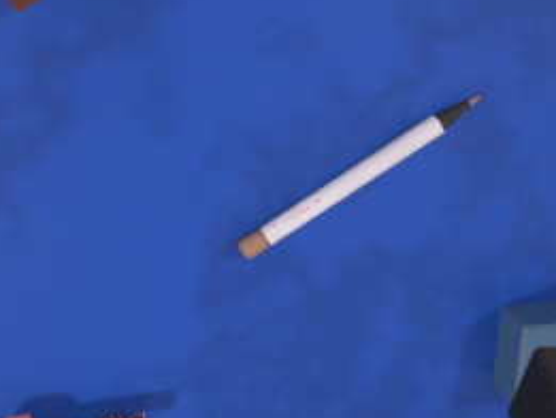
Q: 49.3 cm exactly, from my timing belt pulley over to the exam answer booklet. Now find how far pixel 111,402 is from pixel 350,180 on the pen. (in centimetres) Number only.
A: 11.5
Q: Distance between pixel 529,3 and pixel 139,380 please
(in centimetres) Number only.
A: 18.3
